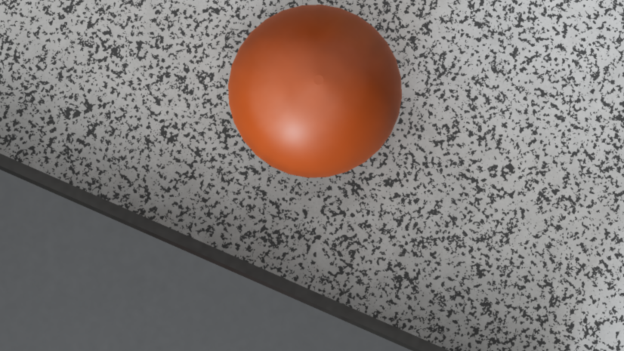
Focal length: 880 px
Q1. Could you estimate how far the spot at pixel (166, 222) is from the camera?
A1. Approximately 0.253 metres.

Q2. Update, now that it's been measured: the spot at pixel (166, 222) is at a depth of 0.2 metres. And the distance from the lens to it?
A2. 0.2 metres.

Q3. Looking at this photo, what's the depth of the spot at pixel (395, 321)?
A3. Approximately 0.201 metres.

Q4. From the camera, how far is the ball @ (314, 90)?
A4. Approximately 0.166 metres.

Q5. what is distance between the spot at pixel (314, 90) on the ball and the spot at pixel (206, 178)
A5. Approximately 0.046 metres.

